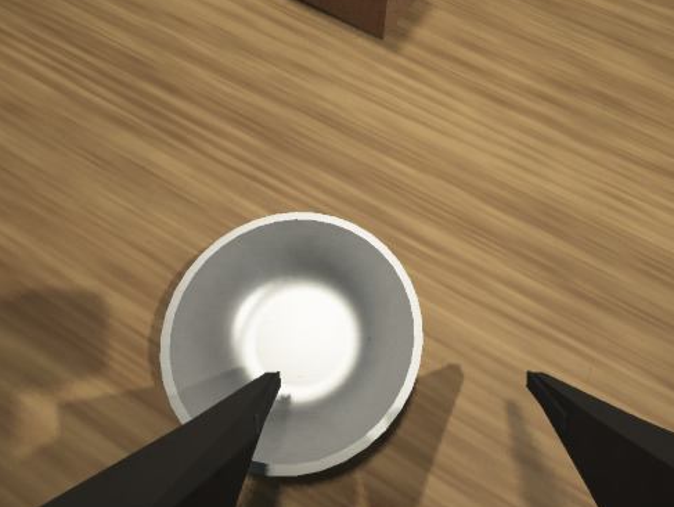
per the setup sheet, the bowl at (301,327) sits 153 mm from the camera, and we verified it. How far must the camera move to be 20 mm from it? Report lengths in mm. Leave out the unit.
133

